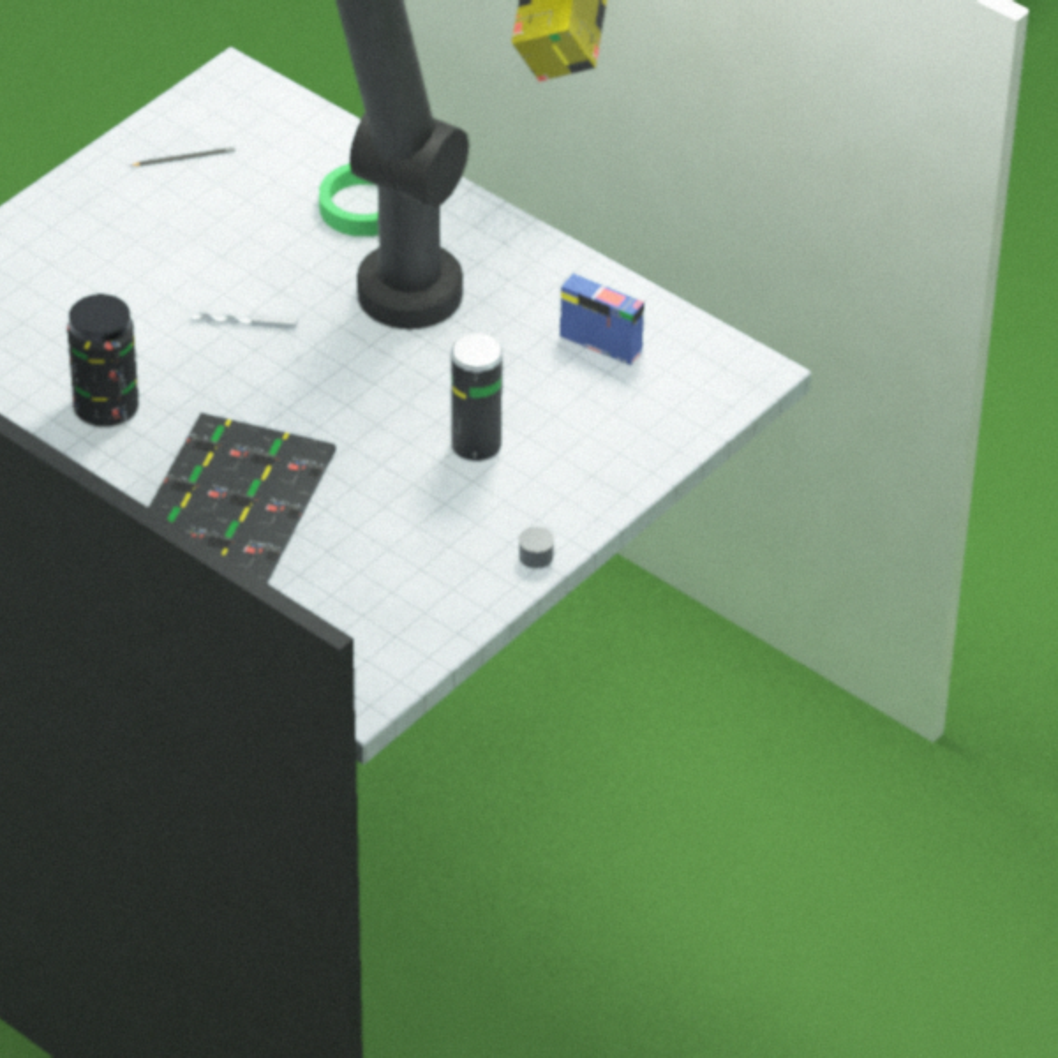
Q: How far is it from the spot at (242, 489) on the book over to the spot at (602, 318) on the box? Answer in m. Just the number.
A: 0.43
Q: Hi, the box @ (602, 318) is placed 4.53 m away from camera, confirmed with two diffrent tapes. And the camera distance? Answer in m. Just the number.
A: 4.53
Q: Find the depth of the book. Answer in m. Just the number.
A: 4.41
